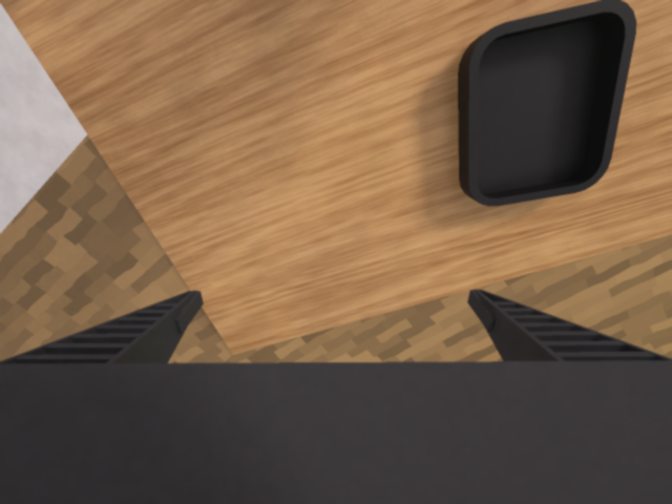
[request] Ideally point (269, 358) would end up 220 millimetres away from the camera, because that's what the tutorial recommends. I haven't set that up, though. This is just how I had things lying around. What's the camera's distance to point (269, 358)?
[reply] 266 millimetres
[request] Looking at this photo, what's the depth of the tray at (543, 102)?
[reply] 169 millimetres
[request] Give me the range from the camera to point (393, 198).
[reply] 199 millimetres
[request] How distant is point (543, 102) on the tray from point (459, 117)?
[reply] 48 millimetres
